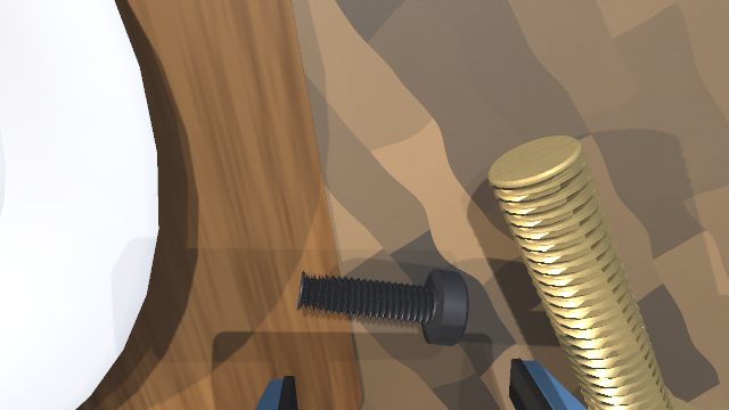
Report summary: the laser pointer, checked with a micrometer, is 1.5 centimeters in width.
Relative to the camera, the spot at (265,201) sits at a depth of 11 centimeters.
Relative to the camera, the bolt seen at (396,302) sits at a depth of 11 centimeters.
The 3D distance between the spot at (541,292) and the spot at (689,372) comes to 8 centimeters.
